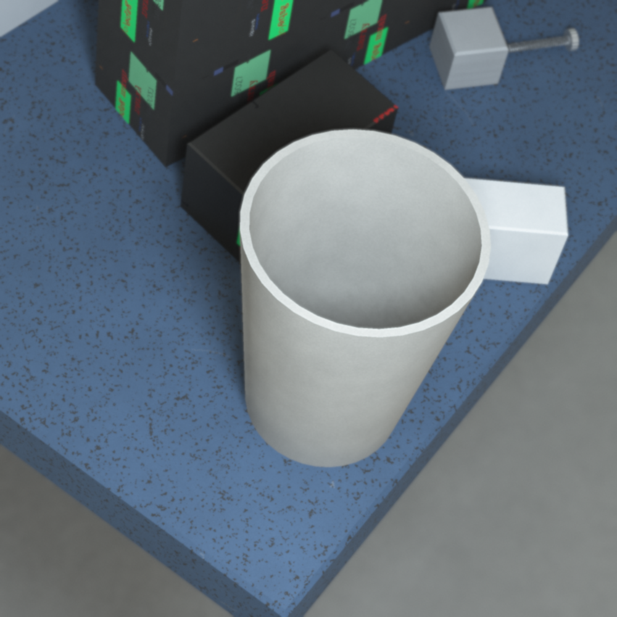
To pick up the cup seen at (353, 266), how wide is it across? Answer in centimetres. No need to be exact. 8 cm.
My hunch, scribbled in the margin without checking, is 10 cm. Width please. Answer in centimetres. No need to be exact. 8 cm.
